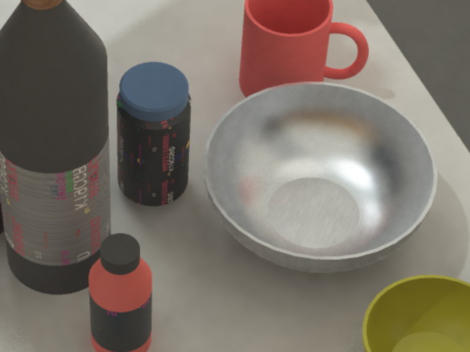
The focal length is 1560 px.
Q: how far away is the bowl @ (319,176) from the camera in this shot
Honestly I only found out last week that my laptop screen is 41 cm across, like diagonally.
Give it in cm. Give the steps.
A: Actual span: about 19.3 cm
Opposite edges: (204, 177), (436, 177)
Span in the image = 436 - 204 = 232 px
Depth = focal length * actual span / span in the image = 1560 * 19.3 / 232 = 129.8 cm
